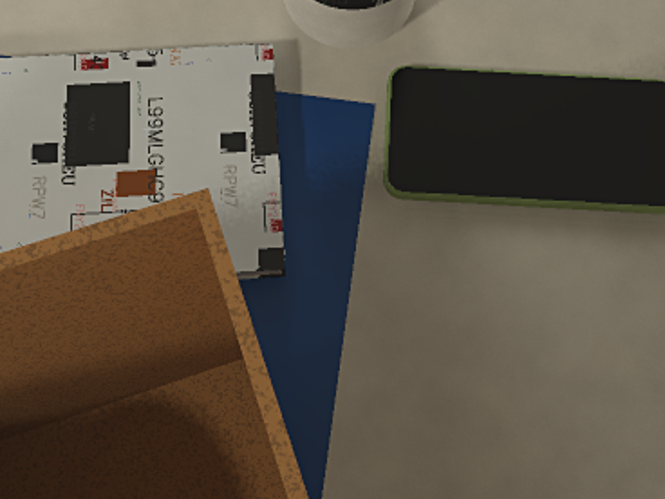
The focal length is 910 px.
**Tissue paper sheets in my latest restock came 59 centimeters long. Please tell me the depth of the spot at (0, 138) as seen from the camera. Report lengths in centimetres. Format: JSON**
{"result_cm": 47}

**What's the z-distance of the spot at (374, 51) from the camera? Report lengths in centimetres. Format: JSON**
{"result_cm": 51}

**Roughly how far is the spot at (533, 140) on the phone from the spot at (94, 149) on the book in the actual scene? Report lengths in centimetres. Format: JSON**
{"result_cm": 23}

